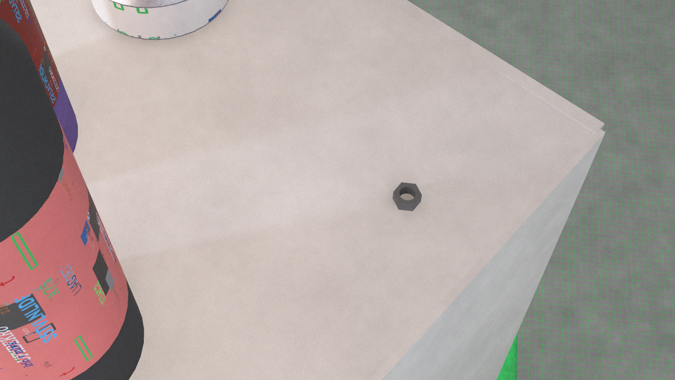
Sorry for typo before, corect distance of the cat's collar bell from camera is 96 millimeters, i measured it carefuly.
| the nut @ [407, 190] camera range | 460 millimeters |
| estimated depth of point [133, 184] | 465 millimeters |
